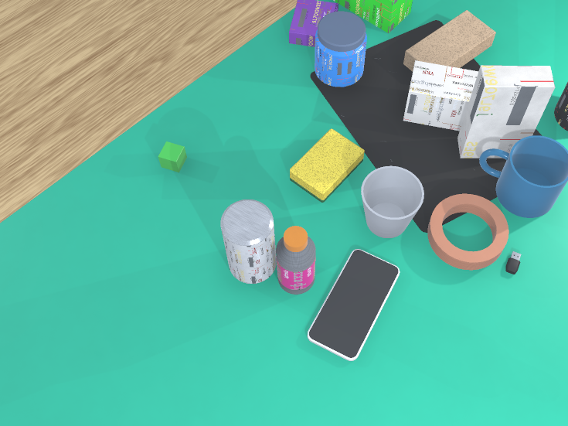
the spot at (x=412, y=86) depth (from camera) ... 104.8 cm.
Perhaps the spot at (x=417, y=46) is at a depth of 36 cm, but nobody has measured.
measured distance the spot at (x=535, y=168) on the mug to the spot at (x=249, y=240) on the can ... 46.3 cm.
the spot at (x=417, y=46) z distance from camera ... 114 cm.
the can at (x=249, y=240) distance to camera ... 87.1 cm.
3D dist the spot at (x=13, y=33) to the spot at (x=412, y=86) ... 171.5 cm.
